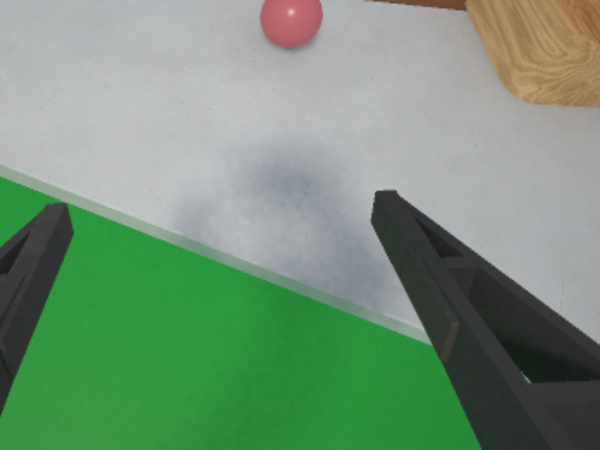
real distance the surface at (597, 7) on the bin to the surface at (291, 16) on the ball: 39.3 cm
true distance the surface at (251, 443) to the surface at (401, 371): 41.7 cm
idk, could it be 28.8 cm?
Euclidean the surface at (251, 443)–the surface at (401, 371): 41.7 cm
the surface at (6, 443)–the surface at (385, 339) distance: 90.8 cm
